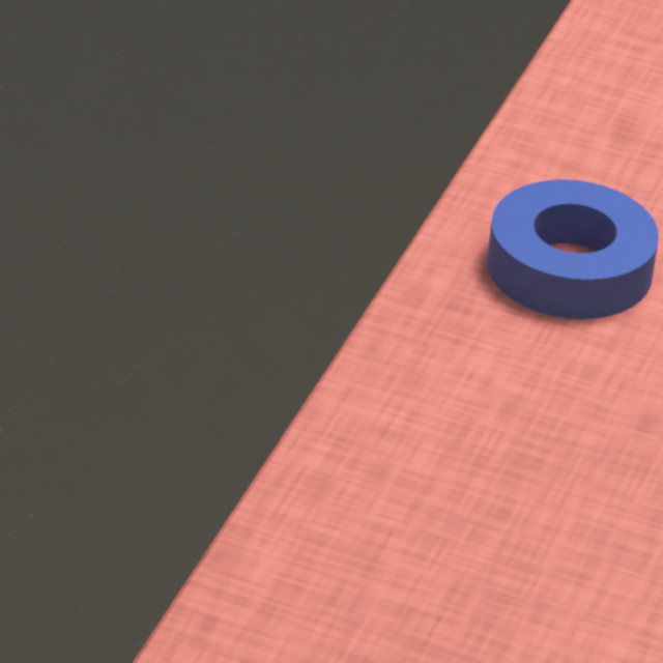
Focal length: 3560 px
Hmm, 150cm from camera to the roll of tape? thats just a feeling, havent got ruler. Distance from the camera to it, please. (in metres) The roll of tape sits about 1.33m away.
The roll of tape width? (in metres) Looks like 0.06m.
